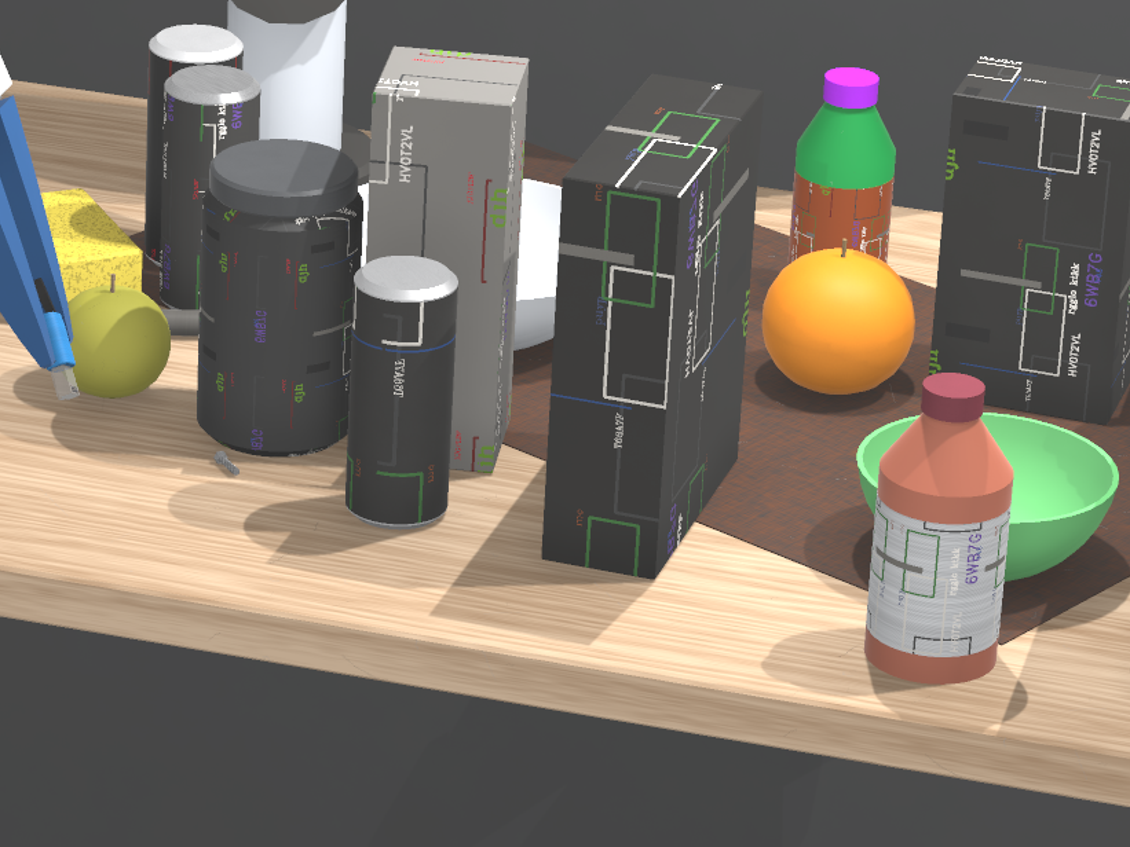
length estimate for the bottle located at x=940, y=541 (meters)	0.15
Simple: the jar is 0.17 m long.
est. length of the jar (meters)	0.17
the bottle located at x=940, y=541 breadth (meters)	0.07
